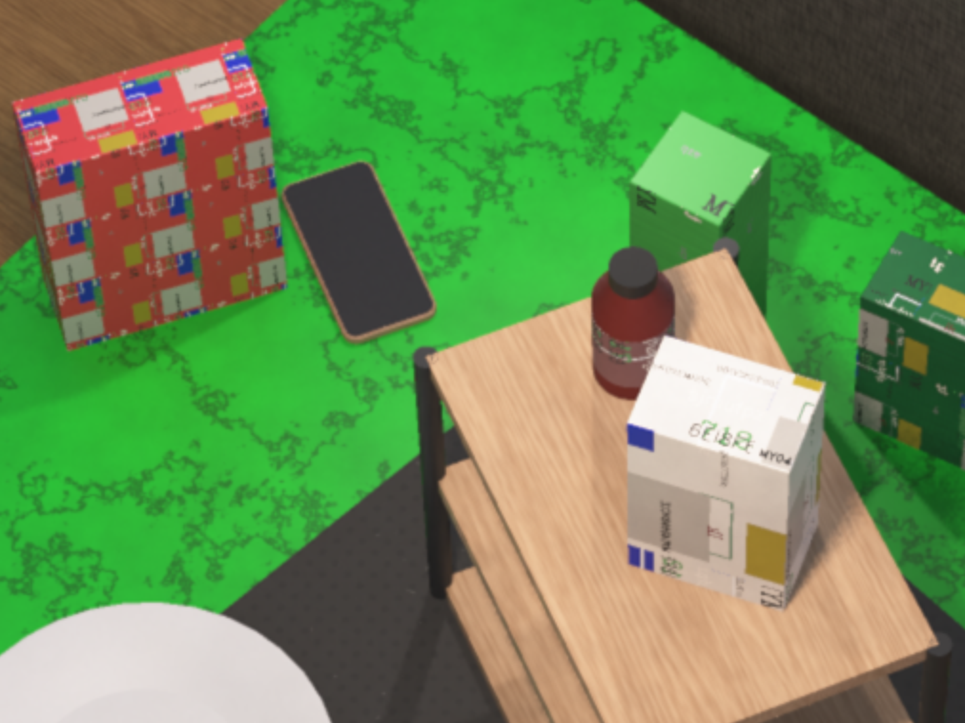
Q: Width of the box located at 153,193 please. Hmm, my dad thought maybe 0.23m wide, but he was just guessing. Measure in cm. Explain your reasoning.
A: Distance: about 334.8 cm
Endpoints: (35, 227), (272, 161)
Size in the image = sqrt((272 - 35)^2 + (227 - 161)^2) = 246 px
Focal length: about 4990 px
Real size = distance * size in the image / focal length = 334.8 * 246 / 4990 = 16.5 cm
